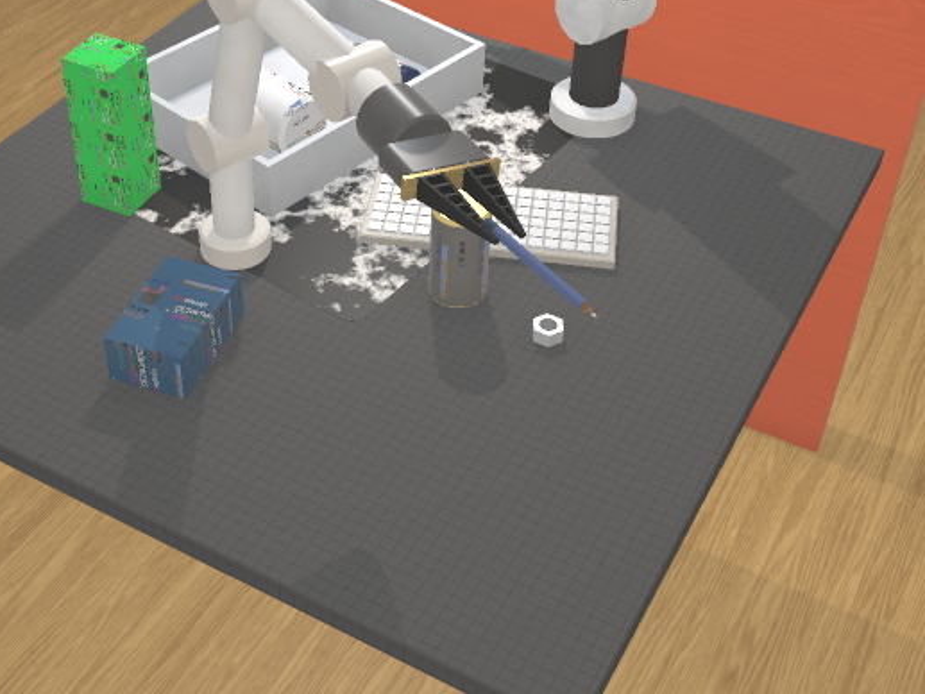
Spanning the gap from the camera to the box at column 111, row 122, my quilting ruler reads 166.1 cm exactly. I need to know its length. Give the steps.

Depth ~ 166.1 cm (from the question)
Opposite edges: (101, 34), (120, 212)
Apparent size = sqrt((120 - 101)**2 + (212 - 34)**2) = 179 px
Focal length ~ 1390 px
Physical size = depth * apparent size / focal length = 166.1 * 179 / 1390 = 21.4 cm
